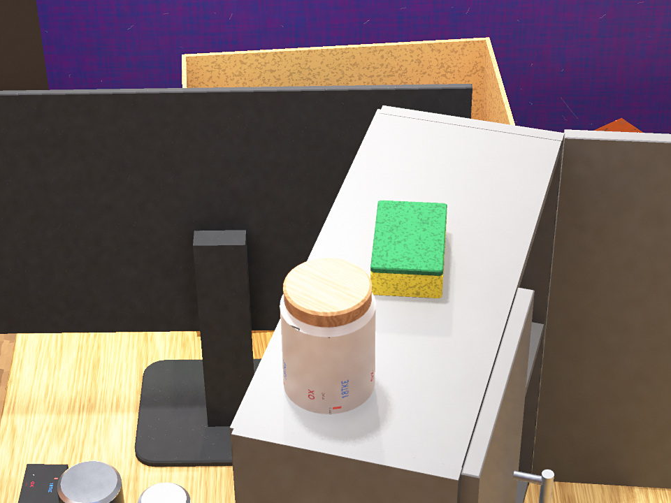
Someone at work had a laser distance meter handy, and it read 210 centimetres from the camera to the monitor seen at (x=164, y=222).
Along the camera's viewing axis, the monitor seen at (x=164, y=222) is 210 centimetres out.
